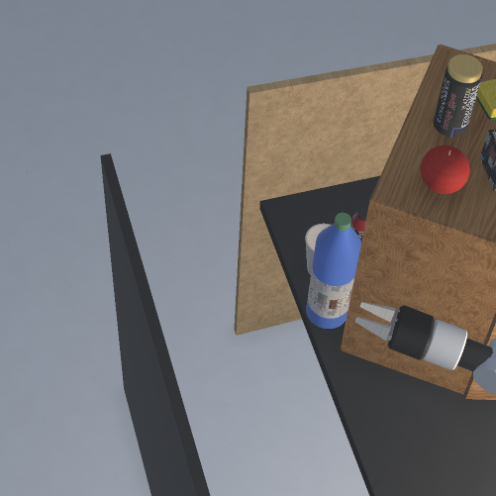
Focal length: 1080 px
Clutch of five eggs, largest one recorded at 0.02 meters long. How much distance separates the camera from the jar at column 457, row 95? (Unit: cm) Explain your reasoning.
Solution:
Physical size ≈ 5.9 cm
Opposite edges: (441, 90), (474, 100)
Size in pixels = sqrt((474 - 441)^2 + (100 - 90)^2) = 34 px
Depth = focal length * physical size / size in pixels = 1080 * 5.9 / 34 = 187.4 cm
